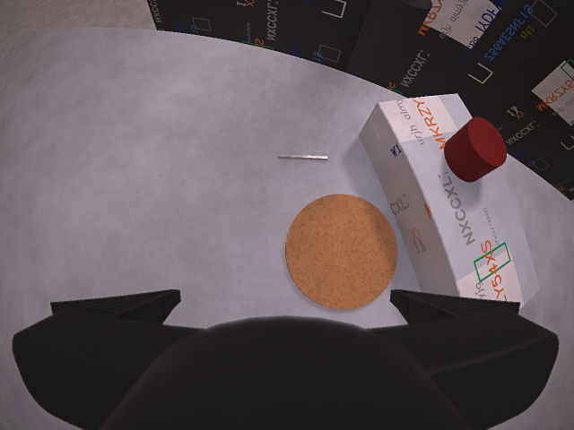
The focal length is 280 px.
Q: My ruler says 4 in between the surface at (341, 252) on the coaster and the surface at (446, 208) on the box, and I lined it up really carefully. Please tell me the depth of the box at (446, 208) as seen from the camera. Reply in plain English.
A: The range from the camera to the box at (446, 208) is 8.1 in.
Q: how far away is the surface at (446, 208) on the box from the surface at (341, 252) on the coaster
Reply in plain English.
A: A straight line from the surface at (341, 252) on the coaster to the surface at (446, 208) on the box would be 4 in long.
